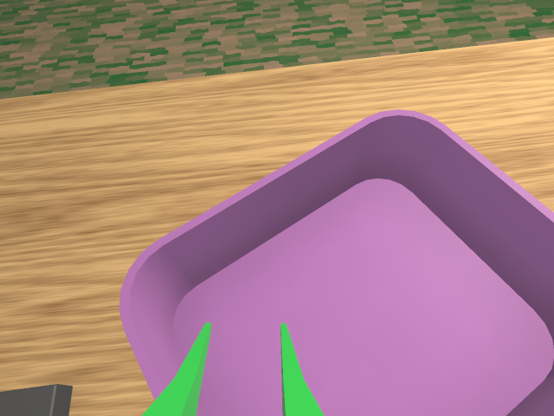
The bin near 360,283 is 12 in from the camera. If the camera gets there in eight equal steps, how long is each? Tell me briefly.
It works out to 1.5 in.
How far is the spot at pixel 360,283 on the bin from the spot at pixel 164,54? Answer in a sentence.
Going straight from the spot at pixel 360,283 on the bin to the spot at pixel 164,54 covers 84 in.
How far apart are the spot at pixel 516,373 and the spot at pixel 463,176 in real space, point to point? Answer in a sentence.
The spot at pixel 516,373 and the spot at pixel 463,176 are 5.8 in apart.
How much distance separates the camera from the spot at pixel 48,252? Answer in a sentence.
The camera sees the spot at pixel 48,252 at a depth of 13.4 in.
